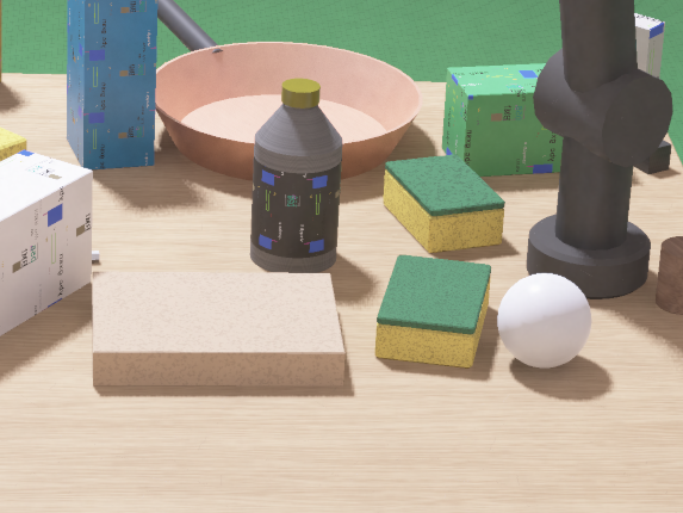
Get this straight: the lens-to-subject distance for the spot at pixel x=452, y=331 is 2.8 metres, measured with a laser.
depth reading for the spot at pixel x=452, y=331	2.8 metres
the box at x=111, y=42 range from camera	3.16 metres
